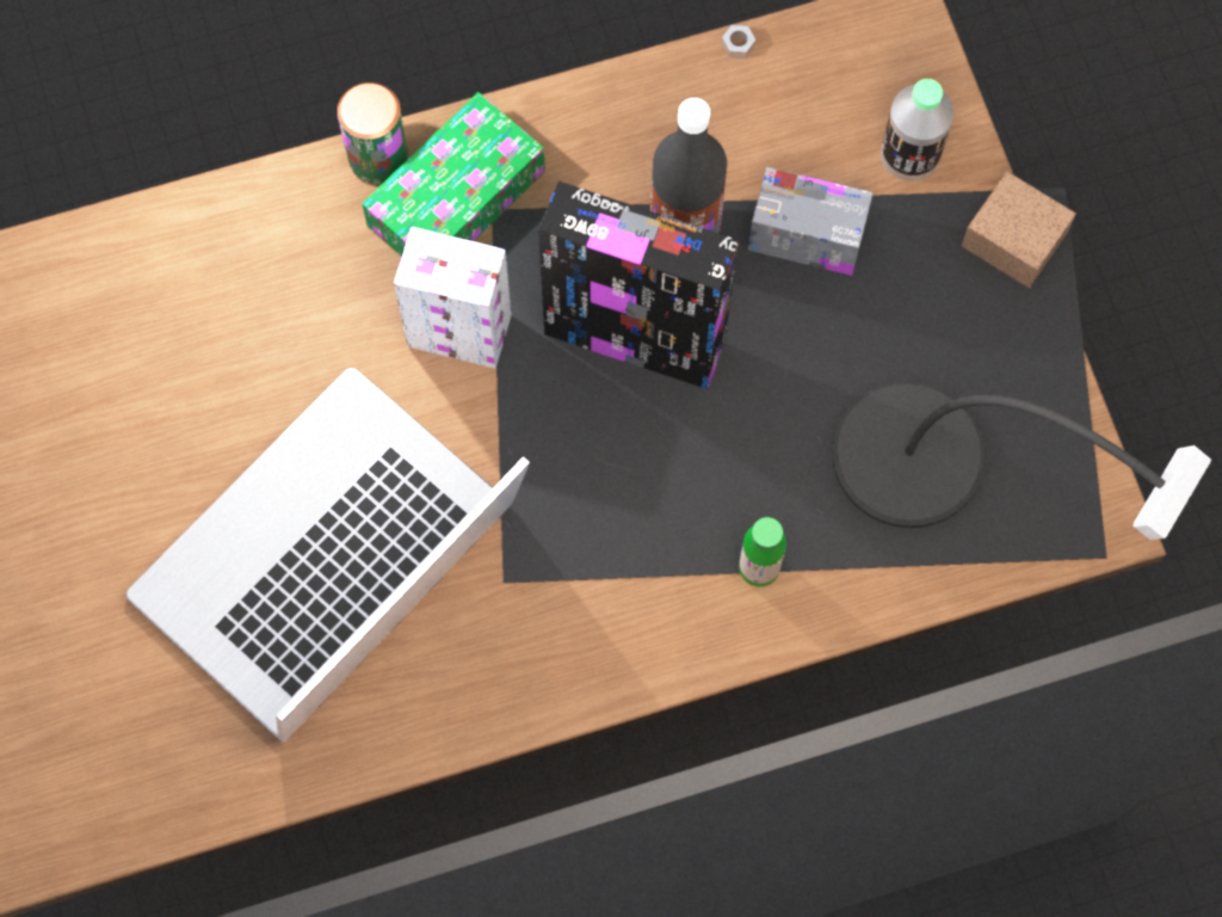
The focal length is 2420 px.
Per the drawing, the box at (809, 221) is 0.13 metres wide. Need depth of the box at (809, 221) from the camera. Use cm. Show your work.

Real size = 13.0 cm (given)
Edges: (755, 207), (862, 234)
Size in the image = √((862 - 755)² + (234 - 207)²) = 110 px
Depth = focal length · real size / size in the image = 2420 · 13.0 / 110 = 286.0 cm
